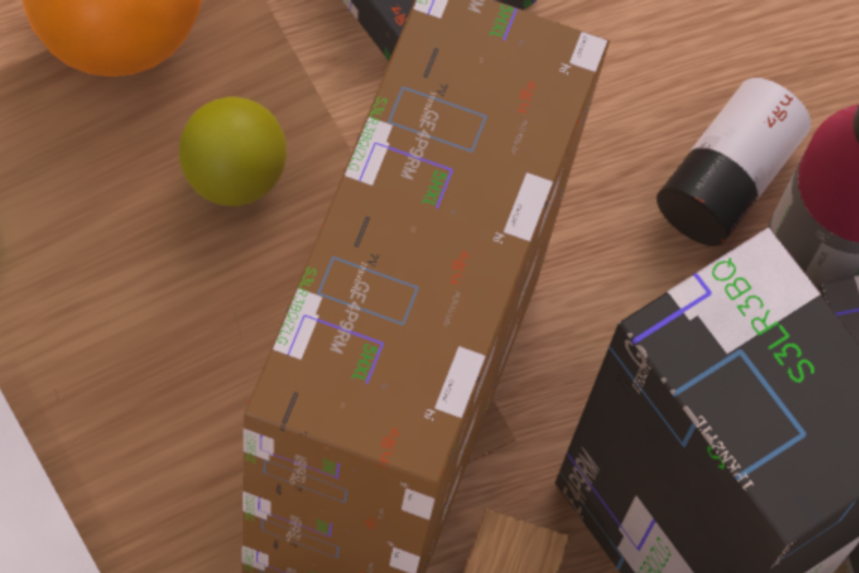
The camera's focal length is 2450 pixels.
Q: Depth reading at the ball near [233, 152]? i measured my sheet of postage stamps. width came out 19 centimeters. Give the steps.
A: Actual span ≈ 4.1 cm
Opposite edges: (180, 151), (285, 151)
Apparent span = 285 − 180 = 105 px
Depth = focal length × actual span / apparent span = 2450 × 4.1 / 105 = 95.7 cm
